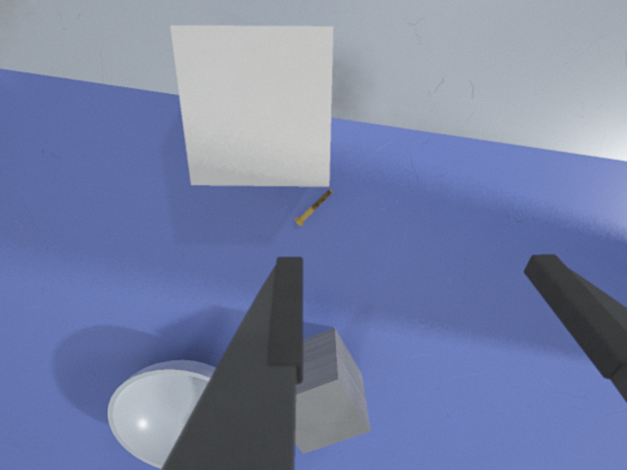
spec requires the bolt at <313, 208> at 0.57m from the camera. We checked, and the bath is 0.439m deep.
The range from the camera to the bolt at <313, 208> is 0.179m.
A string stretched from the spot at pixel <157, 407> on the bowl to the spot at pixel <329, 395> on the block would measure 0.131m.
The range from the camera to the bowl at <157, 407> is 0.232m.
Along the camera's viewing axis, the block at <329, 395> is 0.178m out.
